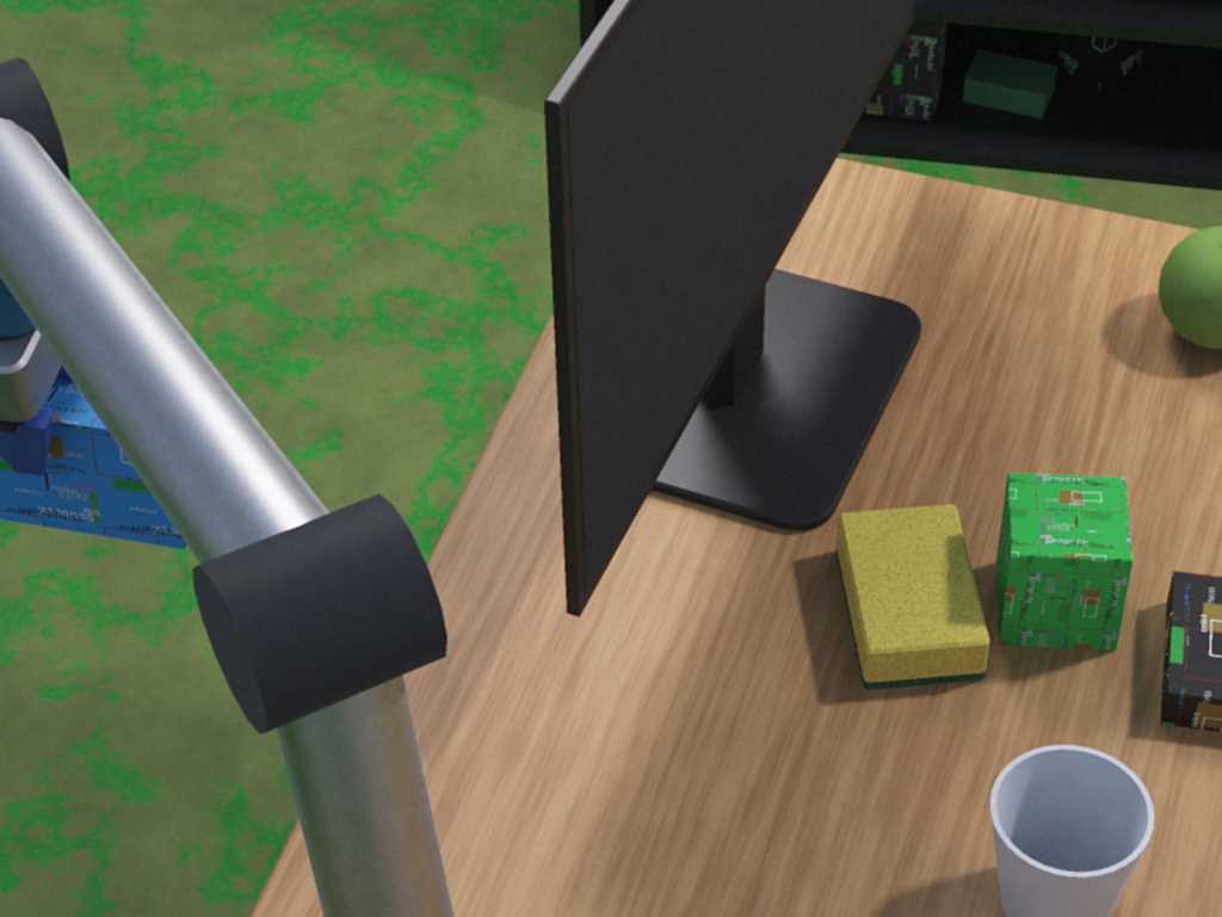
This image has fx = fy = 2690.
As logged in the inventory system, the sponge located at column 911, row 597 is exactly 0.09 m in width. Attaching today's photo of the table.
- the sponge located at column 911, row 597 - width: 0.09 m
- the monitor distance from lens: 1.77 m
